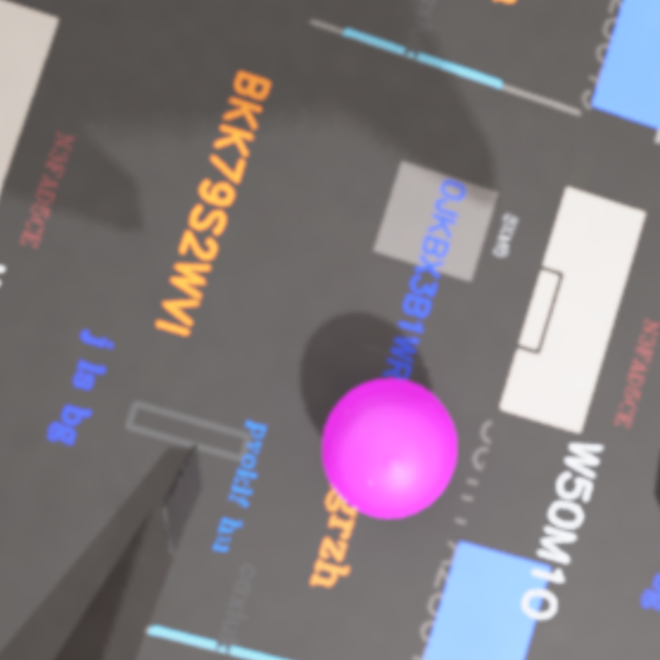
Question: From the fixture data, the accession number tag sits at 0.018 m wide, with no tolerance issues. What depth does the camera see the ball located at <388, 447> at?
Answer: approx. 0.204 m

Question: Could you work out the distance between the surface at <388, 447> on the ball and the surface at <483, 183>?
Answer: approx. 0.093 m

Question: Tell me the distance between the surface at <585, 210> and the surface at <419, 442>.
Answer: approx. 0.099 m

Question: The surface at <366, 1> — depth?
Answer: approx. 0.233 m

